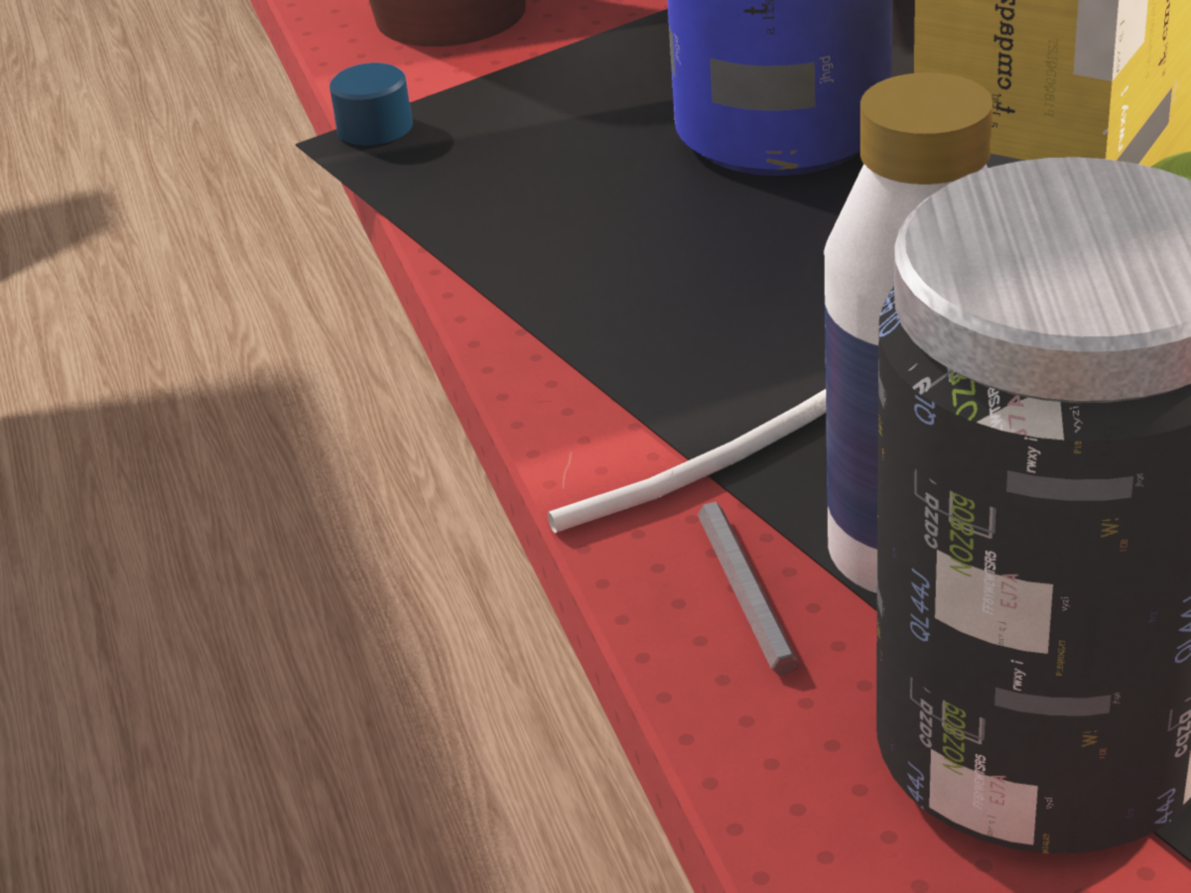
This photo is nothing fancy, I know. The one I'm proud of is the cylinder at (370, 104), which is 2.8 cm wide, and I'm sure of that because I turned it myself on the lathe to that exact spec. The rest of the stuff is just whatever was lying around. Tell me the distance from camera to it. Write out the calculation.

True size: about 2.8 cm (as stated)
Endpoints: (334, 110), (408, 98)
Apparent size = sqrt((408 - 334)^2 + (110 - 98)^2) = 75 px
Focal length: about 2020 px
Depth = focal length * true size / apparent size = 2020 * 2.8 / 75 = 75.4 cm
